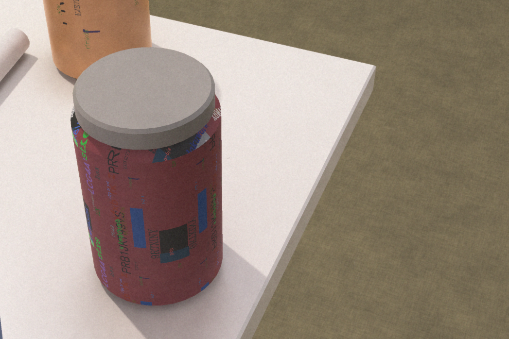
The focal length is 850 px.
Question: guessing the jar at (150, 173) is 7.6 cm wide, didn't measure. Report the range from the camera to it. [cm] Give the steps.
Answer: Actual size: about 8.5 cm
Edges: (79, 177), (221, 175)
Size in the image = sqrt((221 - 79)^2 + (177 - 175)^2) = 142 px
Distance from the camera = focal length * actual size / size in the image = 850 * 8.5 / 142 = 50.9 cm
